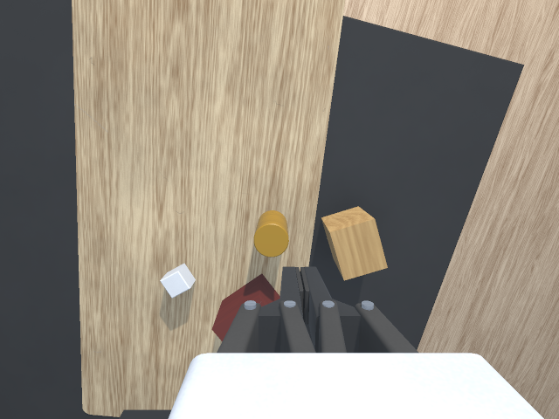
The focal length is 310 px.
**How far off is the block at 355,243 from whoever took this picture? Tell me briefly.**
Roughly 23.9 cm from the viewpoint.

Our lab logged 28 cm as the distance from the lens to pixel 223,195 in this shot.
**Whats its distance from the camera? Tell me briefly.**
28 cm, as you mentioned.

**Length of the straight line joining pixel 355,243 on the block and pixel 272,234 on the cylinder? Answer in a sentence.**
I get 6.5 cm.

